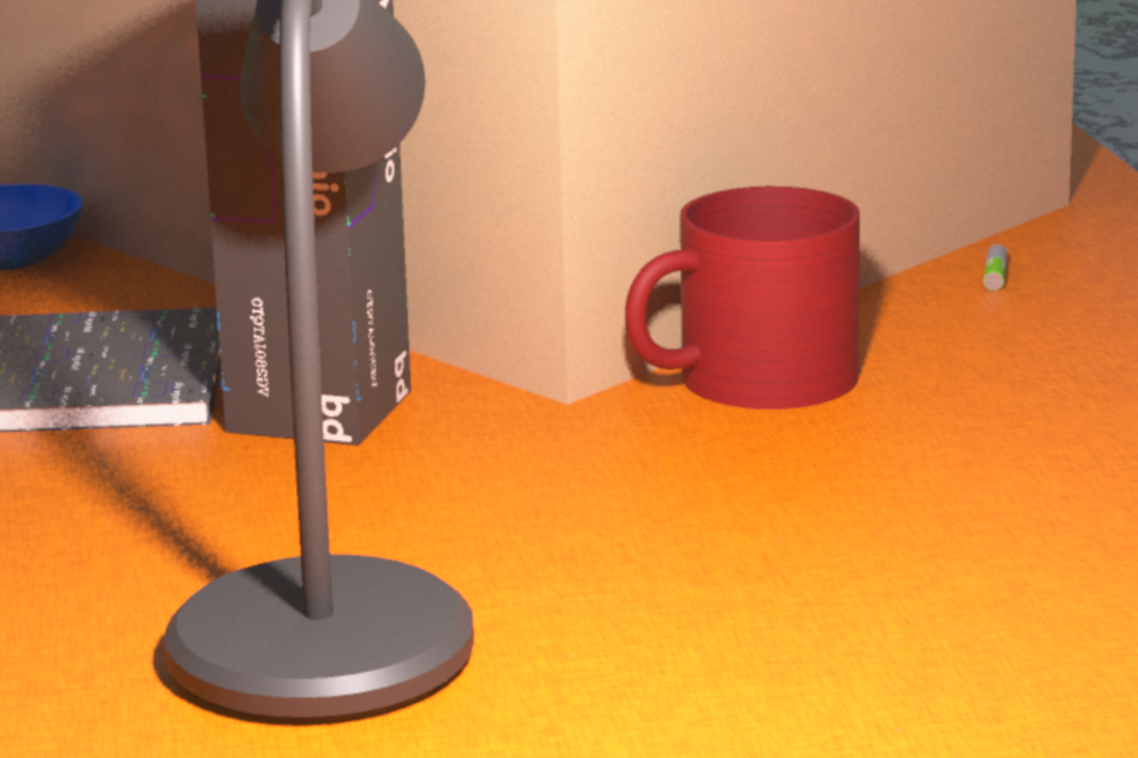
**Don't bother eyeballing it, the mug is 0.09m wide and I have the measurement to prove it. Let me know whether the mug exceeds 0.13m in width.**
no

